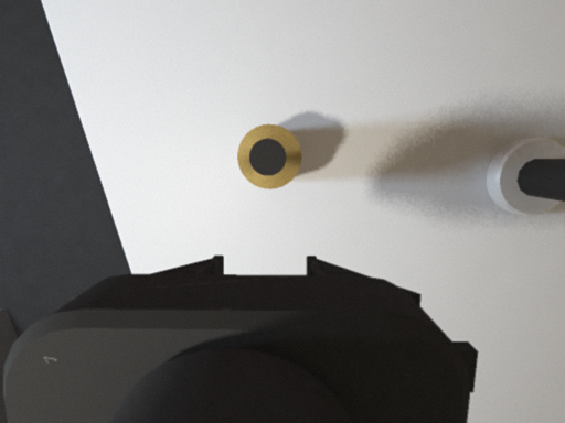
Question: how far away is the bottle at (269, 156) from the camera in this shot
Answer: About 26.1 cm.

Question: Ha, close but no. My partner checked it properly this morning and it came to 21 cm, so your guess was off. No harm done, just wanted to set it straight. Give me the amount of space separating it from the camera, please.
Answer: 21 cm.

